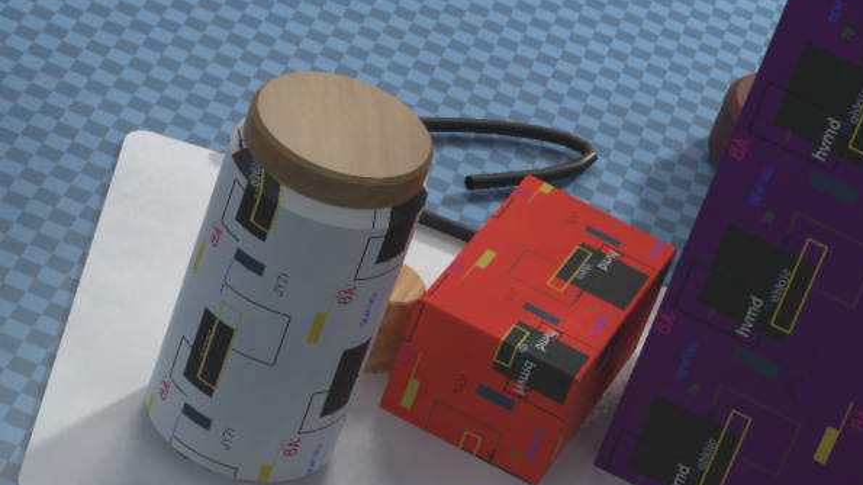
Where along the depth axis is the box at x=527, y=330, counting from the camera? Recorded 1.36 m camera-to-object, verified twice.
1.36 m
